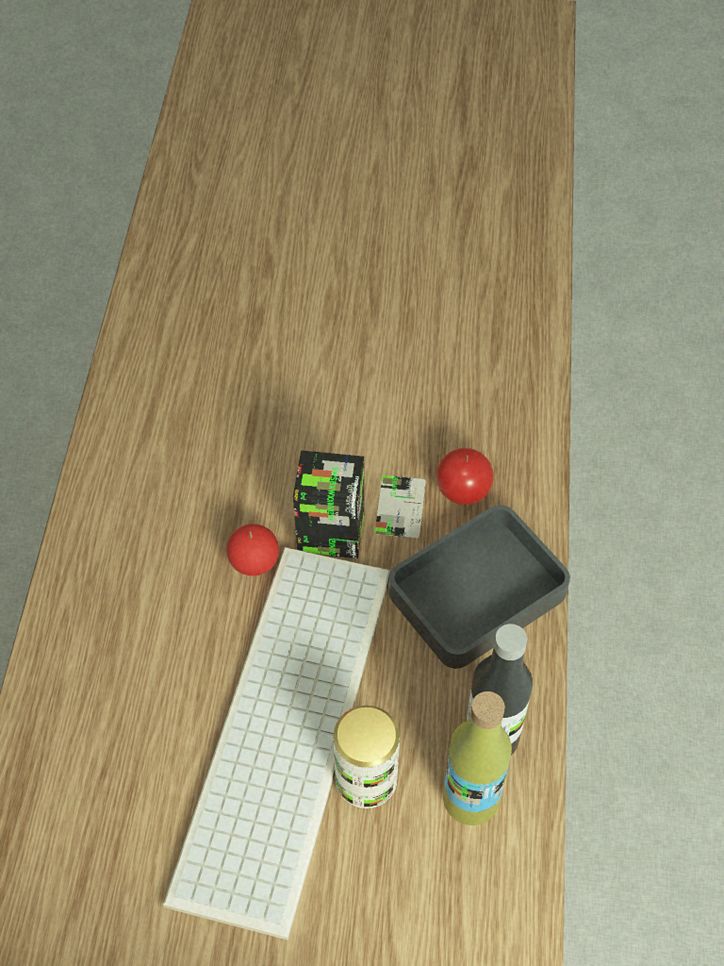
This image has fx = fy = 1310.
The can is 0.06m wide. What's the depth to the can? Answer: around 1.24m
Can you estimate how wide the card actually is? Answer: around 0.05m
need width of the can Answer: 0.06m
